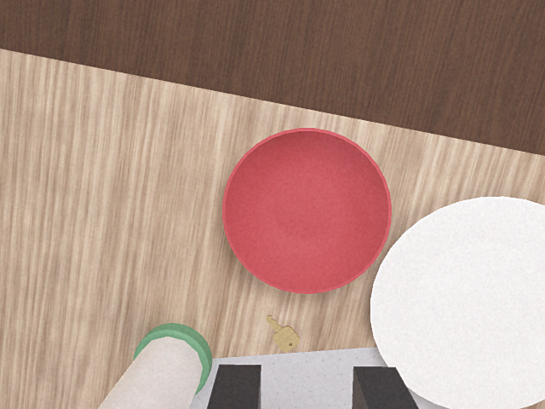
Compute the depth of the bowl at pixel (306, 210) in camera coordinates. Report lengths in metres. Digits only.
0.446

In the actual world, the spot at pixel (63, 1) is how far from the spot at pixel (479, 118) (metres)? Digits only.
1.069

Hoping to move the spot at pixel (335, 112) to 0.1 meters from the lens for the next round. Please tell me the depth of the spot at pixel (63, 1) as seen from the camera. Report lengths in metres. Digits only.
1.038

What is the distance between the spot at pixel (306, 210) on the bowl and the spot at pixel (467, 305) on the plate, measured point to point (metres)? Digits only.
0.202

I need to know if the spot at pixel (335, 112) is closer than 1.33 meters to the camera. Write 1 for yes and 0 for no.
1

